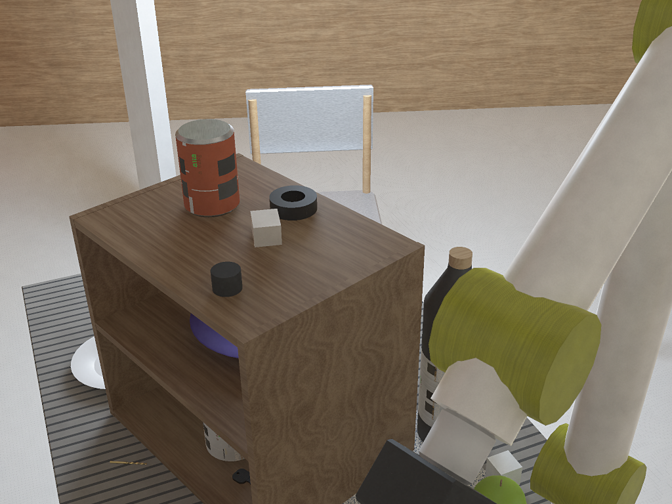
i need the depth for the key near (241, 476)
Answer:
The key near (241, 476) sits about 1127 mm away.
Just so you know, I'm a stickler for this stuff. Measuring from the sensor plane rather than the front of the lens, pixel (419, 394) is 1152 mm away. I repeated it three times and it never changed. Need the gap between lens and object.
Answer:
The stated value is 1152 mm.
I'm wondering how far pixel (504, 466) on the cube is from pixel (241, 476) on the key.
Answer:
Straight line: 351 mm.
